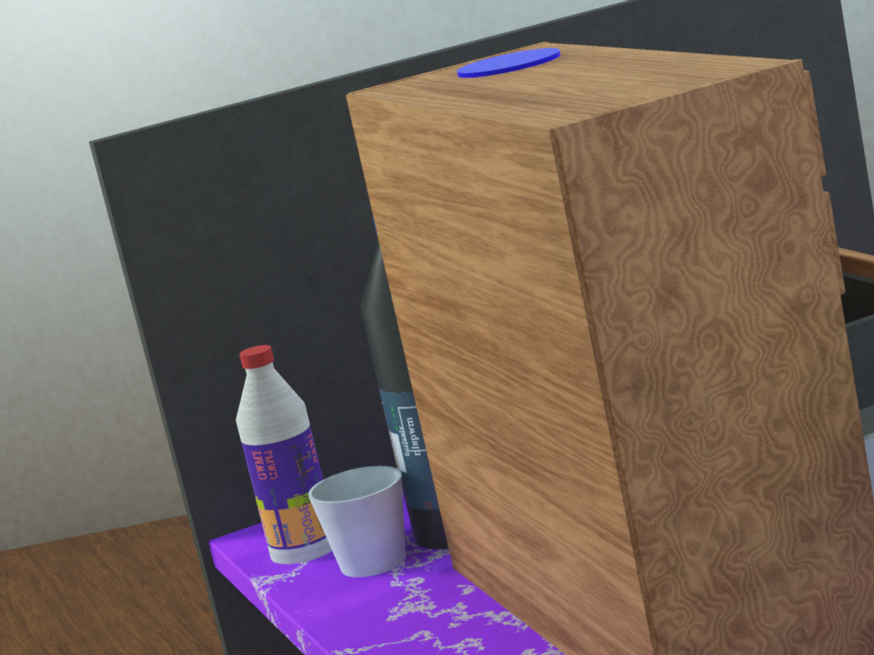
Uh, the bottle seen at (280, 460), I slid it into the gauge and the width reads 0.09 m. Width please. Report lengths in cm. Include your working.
Real size ~ 9.0 cm (your figure)
Answer: 9.0 cm
